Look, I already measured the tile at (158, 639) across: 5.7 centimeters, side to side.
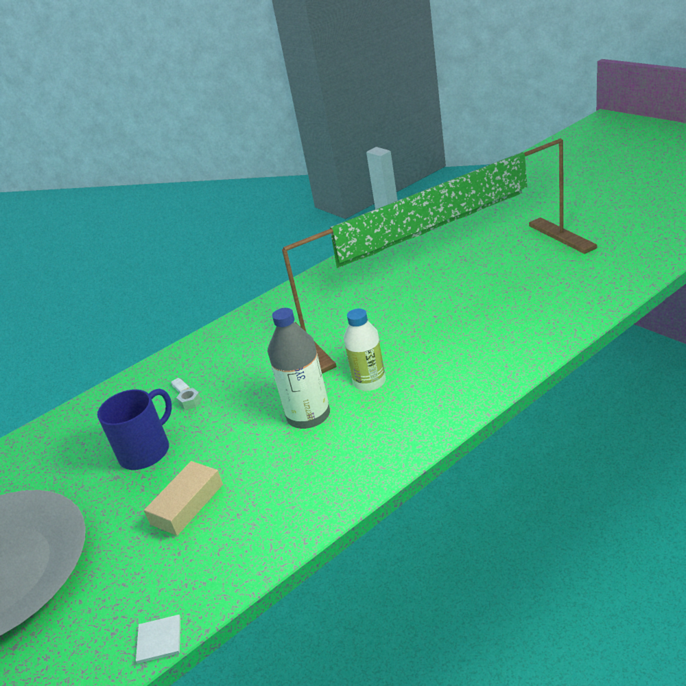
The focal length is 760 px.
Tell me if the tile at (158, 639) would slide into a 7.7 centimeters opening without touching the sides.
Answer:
yep
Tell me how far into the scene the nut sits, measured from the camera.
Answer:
139.3 centimeters
